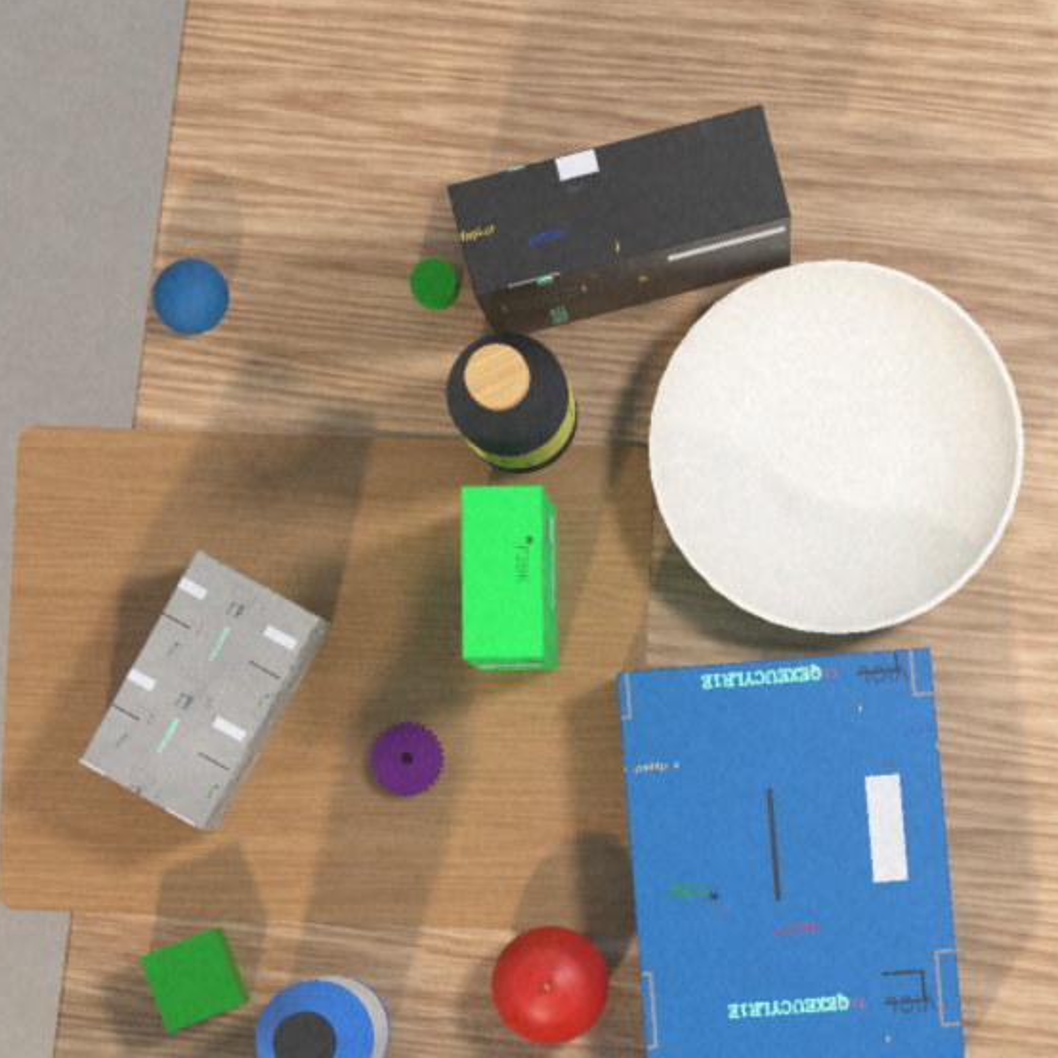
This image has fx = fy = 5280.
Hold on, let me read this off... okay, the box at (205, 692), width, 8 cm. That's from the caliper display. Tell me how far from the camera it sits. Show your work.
Actual size = 8.0 cm (your figure)
Opposite edges: (138, 655), (271, 729)
Size in pixels = sqrt((271 - 138)**2 + (729 - 655)**2) = 152 px
Depth = focal length * actual size / size in pixels = 5280 * 8.0 / 152 = 277.9 cm
